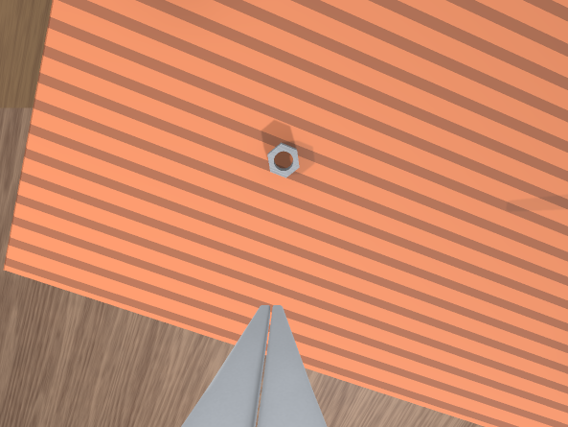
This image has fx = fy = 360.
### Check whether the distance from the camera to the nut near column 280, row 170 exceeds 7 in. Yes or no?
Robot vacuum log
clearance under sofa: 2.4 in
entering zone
Yes

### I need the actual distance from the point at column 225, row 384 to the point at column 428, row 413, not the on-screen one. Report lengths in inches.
Around 47.5 in, point to point.

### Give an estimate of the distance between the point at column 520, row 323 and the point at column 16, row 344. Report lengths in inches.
About 47.4 in.

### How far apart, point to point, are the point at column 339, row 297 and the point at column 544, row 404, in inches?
They're about 8 in apart.

